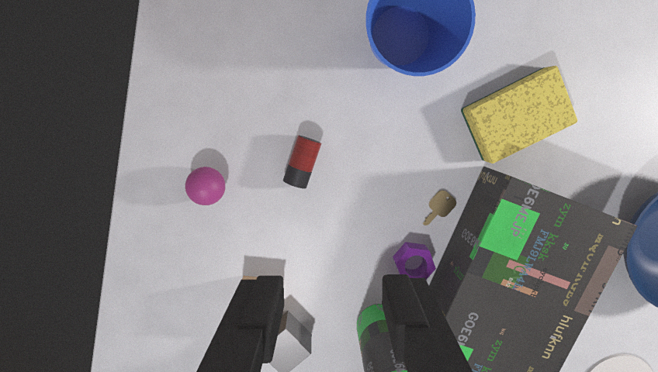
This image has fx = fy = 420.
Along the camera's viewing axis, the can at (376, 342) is 0.4 m out.
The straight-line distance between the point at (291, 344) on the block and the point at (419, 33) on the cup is 0.35 m.
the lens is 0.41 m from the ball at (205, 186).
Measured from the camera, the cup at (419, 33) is 0.42 m away.
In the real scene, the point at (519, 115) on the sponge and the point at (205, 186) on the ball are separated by 0.32 m, point to point.
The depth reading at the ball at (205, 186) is 0.41 m.
